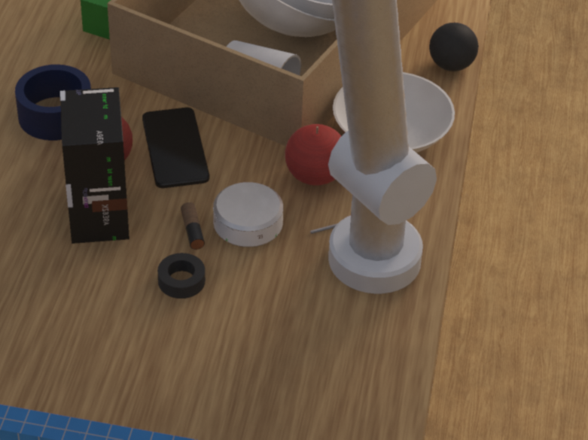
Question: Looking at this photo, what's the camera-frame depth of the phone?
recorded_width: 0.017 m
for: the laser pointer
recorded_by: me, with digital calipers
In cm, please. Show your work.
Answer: Real size ≈ 6.8 cm
Opposite edges: (149, 152), (201, 142)
Apparent size = √((201 - 149)² + (152 - 142)²) = 53 px
Focal length ≈ 1550 px
Distance from the camera = focal length × real size / apparent size = 1550 × 6.8 / 53 = 198.9 cm
